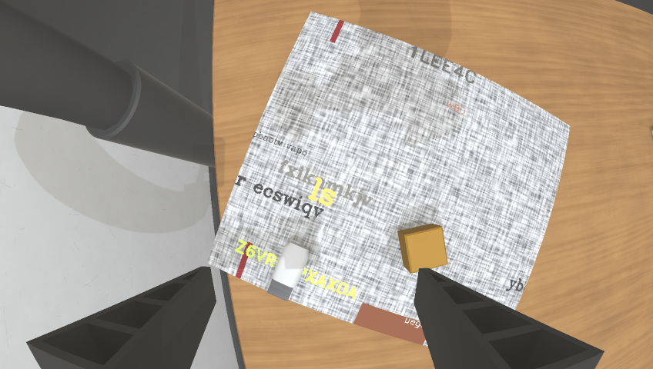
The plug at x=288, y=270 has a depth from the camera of 25 centimetres.
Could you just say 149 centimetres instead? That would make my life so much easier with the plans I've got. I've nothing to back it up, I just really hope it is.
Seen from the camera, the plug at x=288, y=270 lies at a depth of 25 centimetres.
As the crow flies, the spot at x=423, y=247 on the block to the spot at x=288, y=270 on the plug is 11 centimetres.
